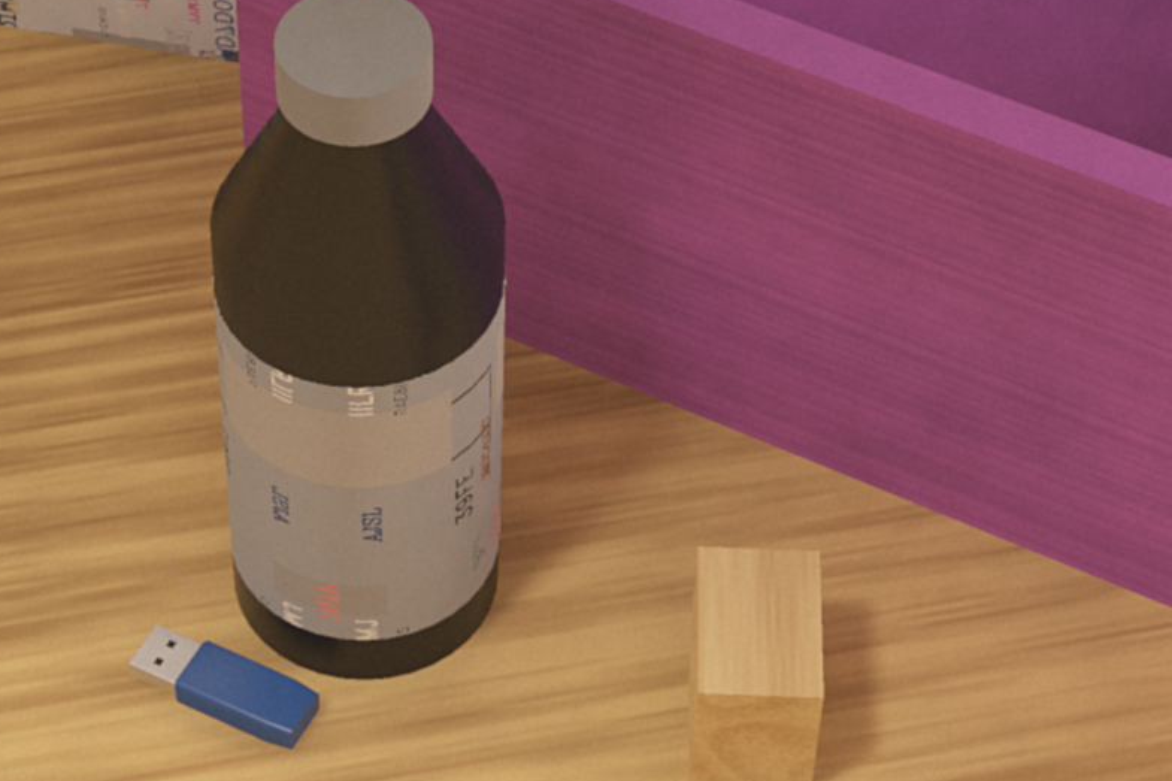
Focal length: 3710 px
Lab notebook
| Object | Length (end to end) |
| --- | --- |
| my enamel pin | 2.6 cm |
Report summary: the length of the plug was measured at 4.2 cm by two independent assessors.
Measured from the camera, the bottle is 72.7 cm away.
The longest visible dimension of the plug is 4.2 cm.
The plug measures 1.5 cm across.
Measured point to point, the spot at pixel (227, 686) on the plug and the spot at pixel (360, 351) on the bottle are 10.7 cm apart.
